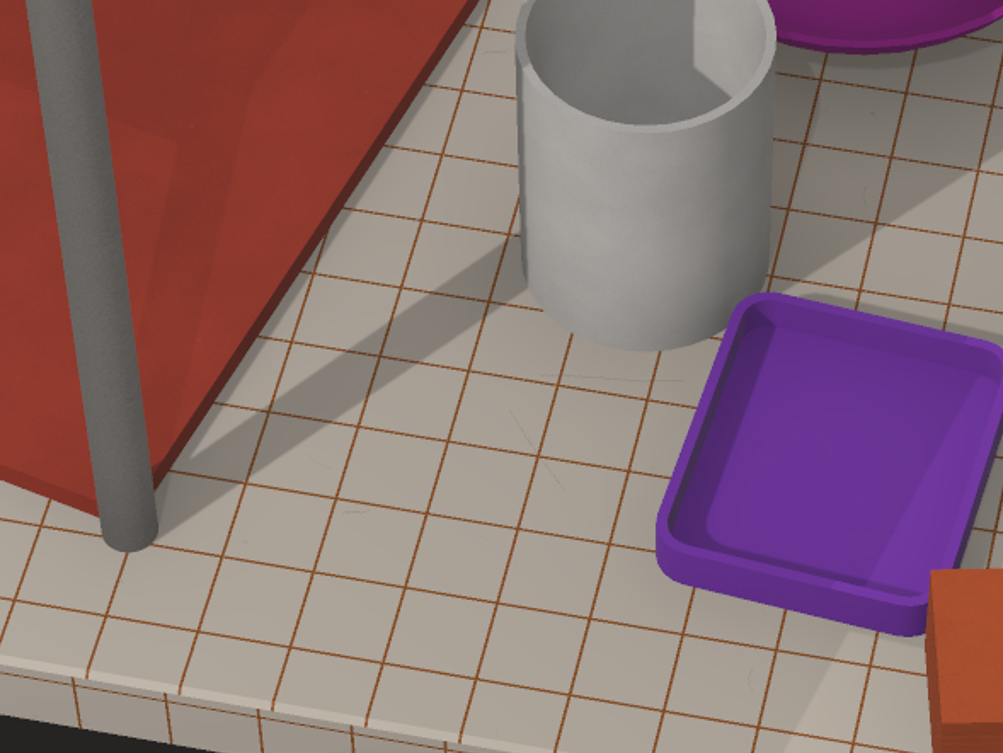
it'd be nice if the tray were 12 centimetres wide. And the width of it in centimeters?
about 9 centimetres
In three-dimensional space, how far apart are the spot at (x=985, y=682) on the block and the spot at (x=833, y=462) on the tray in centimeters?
about 12 centimetres
